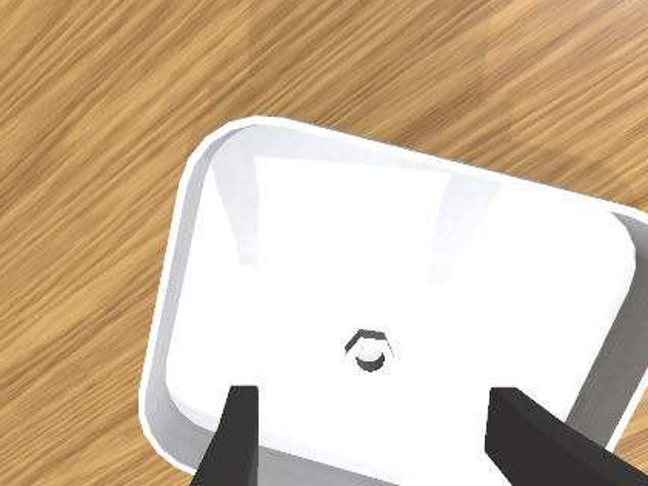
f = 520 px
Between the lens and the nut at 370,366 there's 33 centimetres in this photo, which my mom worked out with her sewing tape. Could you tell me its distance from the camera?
33 centimetres.
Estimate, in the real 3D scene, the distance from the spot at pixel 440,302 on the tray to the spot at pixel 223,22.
About 20.7 centimetres.
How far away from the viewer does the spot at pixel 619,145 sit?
About 30.9 centimetres.
